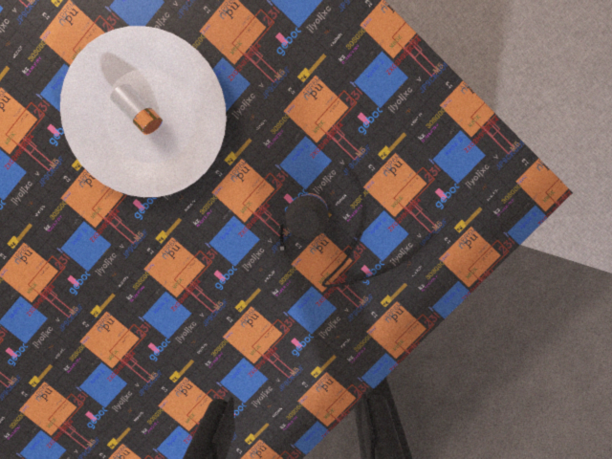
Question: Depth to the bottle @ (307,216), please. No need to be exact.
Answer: 0.37 metres

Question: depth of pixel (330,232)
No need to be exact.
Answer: 0.53 metres

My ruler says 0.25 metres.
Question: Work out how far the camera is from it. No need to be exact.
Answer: 0.25 metres

